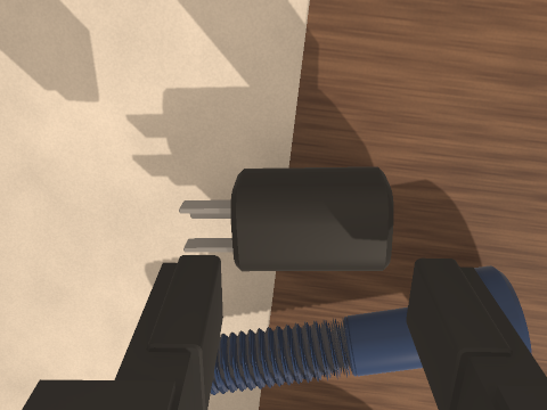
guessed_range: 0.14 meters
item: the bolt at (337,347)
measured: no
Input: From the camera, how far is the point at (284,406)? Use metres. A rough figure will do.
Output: 0.2
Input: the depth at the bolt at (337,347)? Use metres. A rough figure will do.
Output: 0.16
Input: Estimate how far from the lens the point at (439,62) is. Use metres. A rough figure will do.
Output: 0.14
